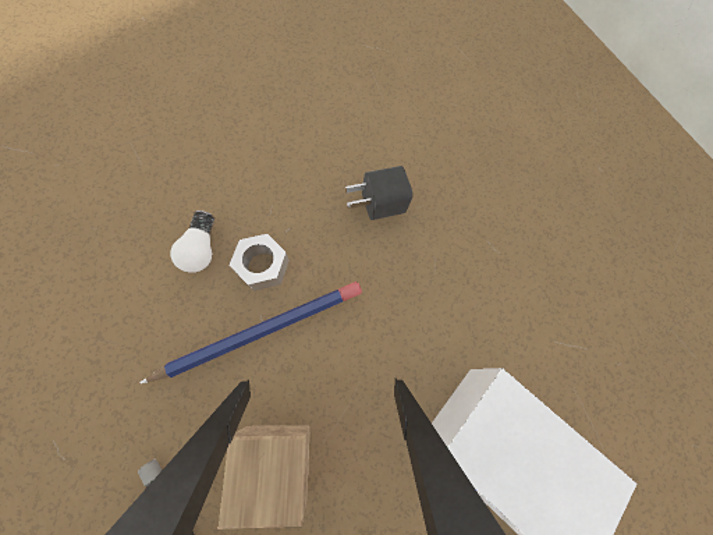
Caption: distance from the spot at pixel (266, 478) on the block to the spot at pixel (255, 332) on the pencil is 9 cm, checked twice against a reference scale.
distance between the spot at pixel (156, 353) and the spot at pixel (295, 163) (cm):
19
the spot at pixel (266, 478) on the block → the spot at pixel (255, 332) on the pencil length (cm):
9
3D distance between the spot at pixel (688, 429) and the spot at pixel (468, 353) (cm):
17
